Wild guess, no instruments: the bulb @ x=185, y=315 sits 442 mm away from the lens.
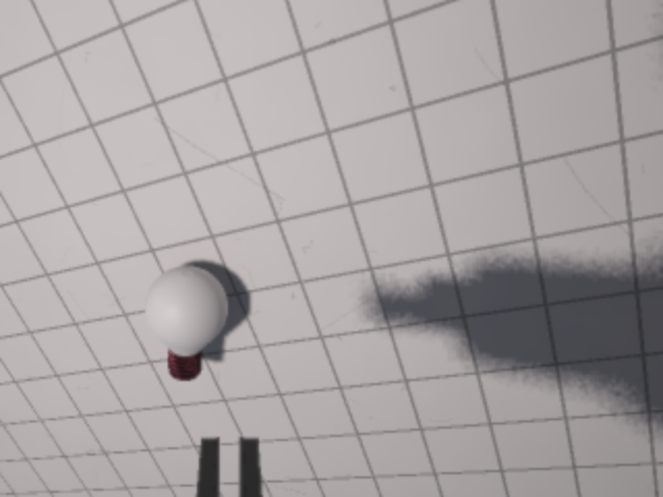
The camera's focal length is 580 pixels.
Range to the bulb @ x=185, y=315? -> 243 mm
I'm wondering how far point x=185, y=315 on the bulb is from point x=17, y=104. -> 121 mm
